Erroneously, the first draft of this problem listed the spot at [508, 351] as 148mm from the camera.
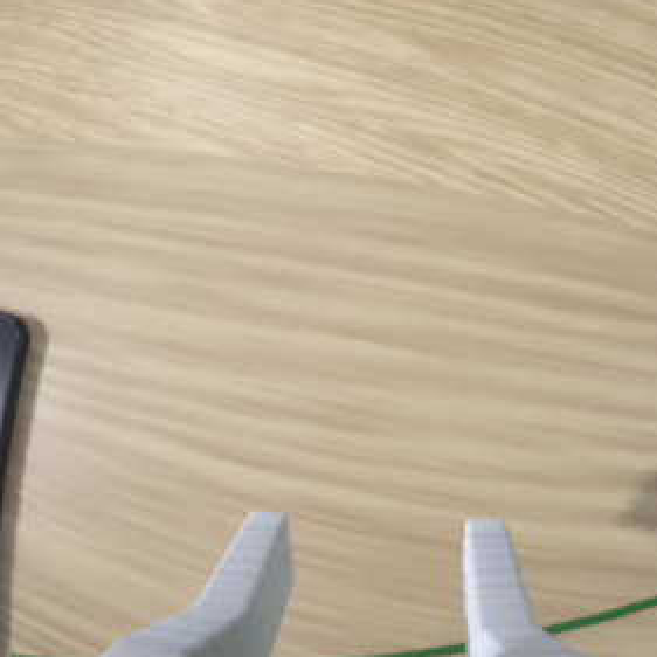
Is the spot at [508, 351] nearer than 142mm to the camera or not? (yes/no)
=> no
